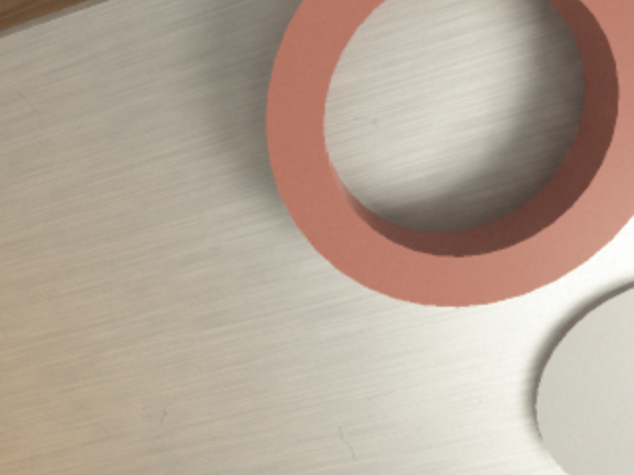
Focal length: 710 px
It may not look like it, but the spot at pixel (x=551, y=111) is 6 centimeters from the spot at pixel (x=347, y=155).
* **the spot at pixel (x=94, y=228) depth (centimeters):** 22.6
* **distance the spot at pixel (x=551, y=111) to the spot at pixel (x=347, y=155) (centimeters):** 6
